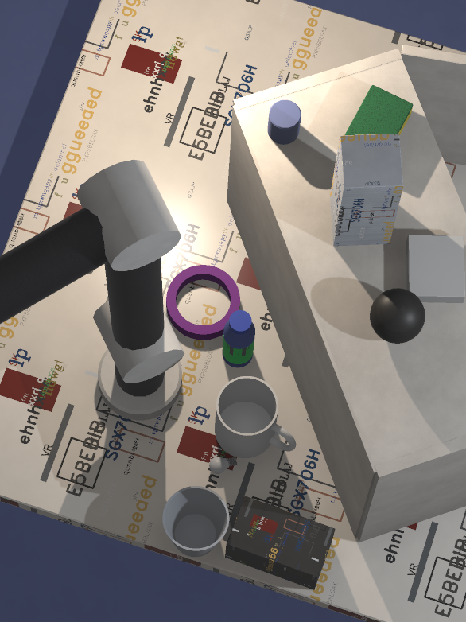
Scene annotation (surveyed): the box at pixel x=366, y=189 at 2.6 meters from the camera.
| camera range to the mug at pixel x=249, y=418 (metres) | 2.98 |
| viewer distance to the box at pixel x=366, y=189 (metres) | 2.6 |
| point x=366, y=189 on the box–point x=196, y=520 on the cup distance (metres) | 0.54 |
